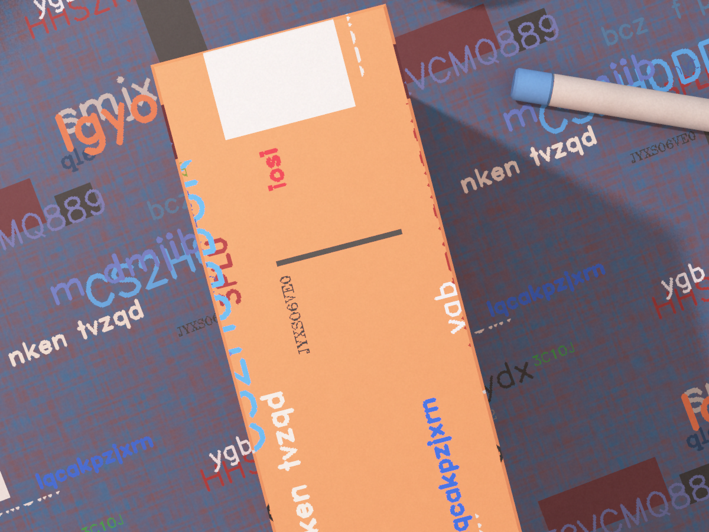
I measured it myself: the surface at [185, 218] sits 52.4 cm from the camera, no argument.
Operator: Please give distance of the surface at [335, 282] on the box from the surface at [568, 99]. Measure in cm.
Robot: 19.6
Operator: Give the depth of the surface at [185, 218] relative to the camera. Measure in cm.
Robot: 52.4
